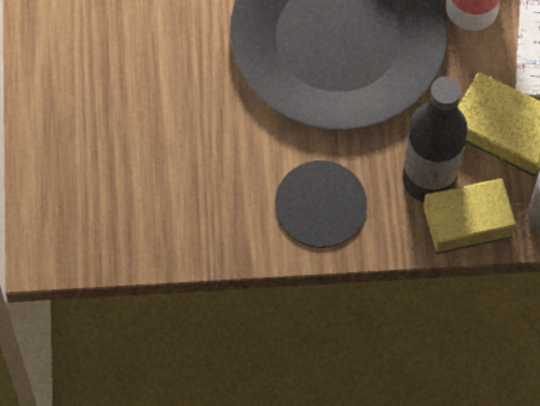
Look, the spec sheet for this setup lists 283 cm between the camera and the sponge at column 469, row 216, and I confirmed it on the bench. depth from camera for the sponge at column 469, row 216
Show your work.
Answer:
Distance = 283.0 cm (from the question)
Answer: 283.0 cm
